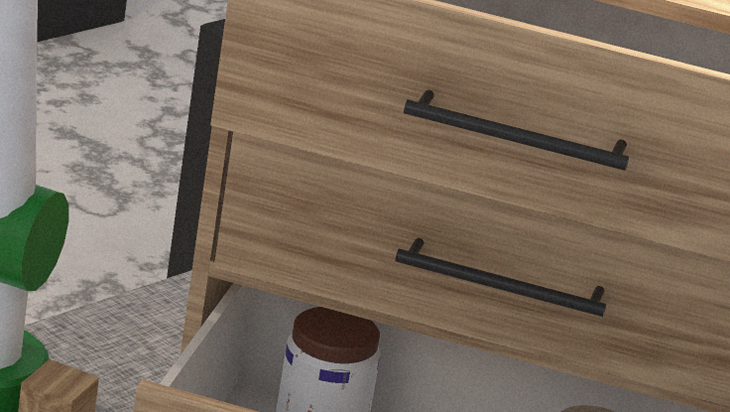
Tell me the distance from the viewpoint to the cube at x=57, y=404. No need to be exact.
around 227 cm
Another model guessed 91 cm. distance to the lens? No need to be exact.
around 227 cm
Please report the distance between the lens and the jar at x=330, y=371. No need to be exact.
around 224 cm
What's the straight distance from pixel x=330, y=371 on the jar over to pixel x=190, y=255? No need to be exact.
around 144 cm
